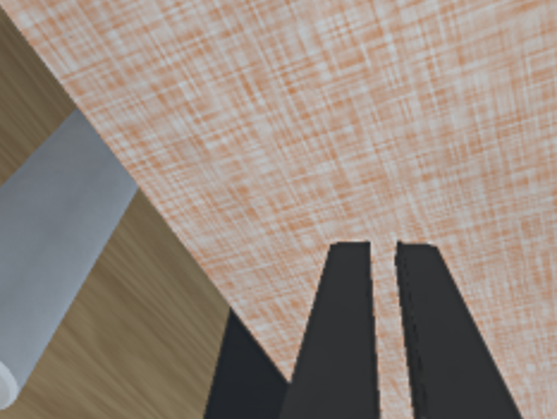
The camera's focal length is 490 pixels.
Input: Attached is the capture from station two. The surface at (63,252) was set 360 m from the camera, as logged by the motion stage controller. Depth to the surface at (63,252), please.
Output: It looks closer to 360mm, so I'd double-check that 360 m.
